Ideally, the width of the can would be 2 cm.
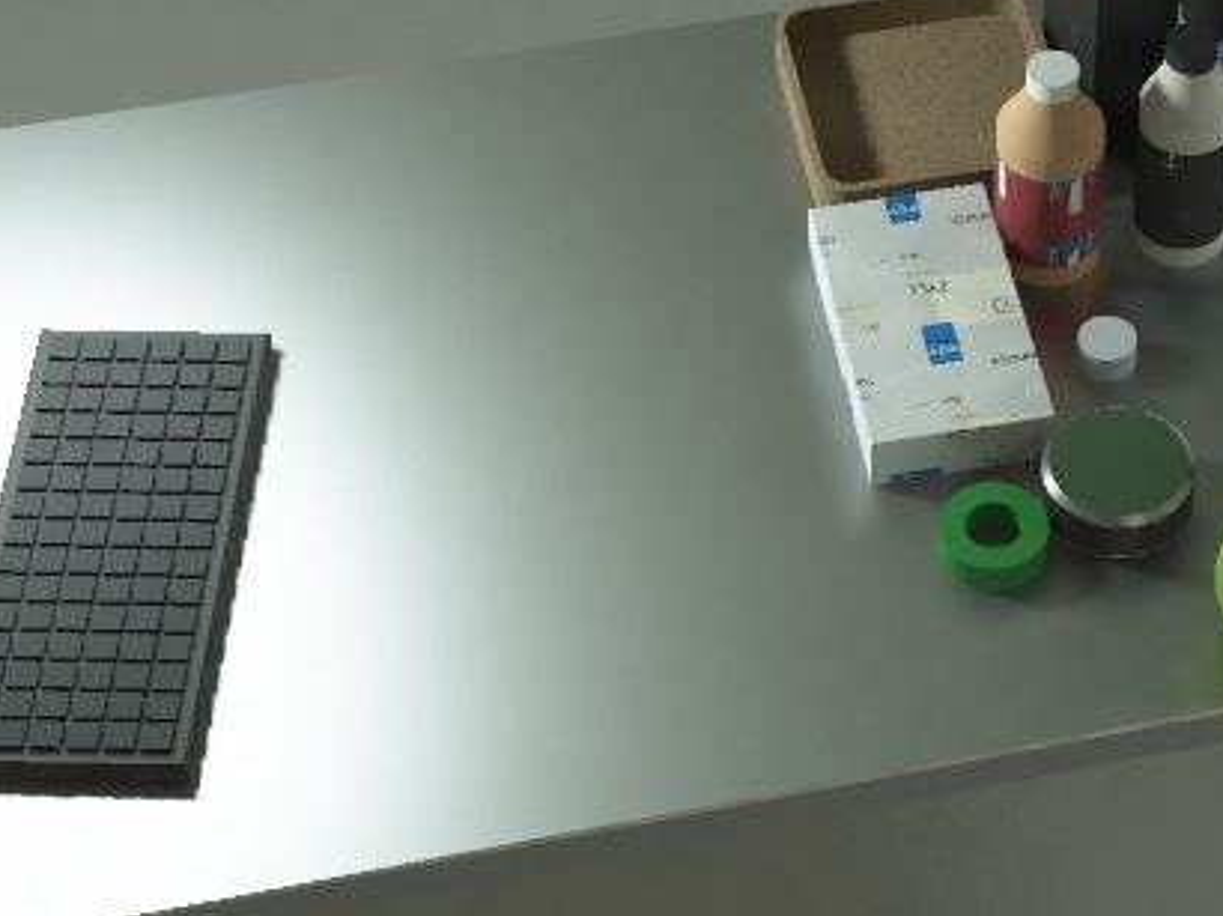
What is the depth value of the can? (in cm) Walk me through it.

Physical span ≈ 8.3 cm
Edge pixels: (1042, 483), (1194, 483)
Span in the image = 1194 - 1042 = 152 px
Focal length ≈ 3960 px
Distance from the camera = focal length · physical span / span in the image = 3960 · 8.3 / 152 = 216.2 cm
